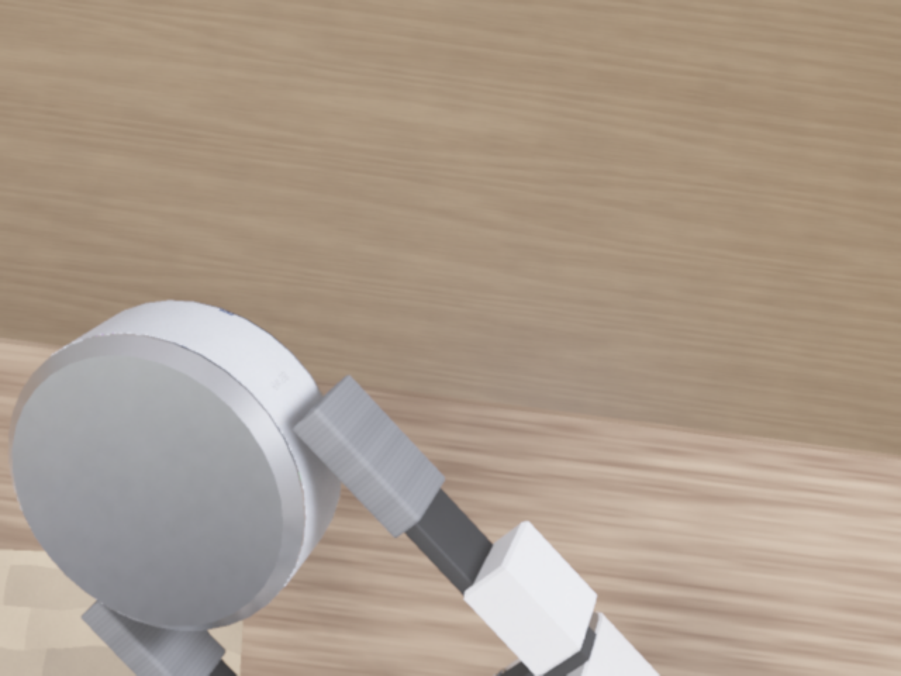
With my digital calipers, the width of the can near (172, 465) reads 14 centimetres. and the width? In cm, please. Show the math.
Real size = 14.0 cm (given)
There's nothing to calculate: the width is 14.0 cm.
